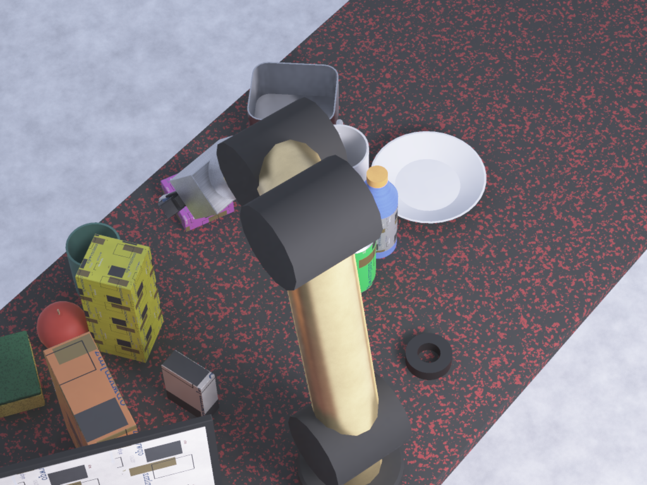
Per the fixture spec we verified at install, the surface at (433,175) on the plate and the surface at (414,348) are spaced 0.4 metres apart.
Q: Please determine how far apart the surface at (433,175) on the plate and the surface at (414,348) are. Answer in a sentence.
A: As the crow flies, the surface at (433,175) on the plate to the surface at (414,348) is 0.4 metres.
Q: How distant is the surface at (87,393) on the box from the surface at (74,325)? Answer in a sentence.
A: Measured point to point, the surface at (87,393) on the box and the surface at (74,325) are 0.3 metres apart.
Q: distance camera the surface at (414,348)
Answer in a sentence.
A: The depth at the surface at (414,348) is 2.8 metres.
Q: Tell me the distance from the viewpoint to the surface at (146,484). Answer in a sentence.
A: The depth of the surface at (146,484) is 2.1 metres.
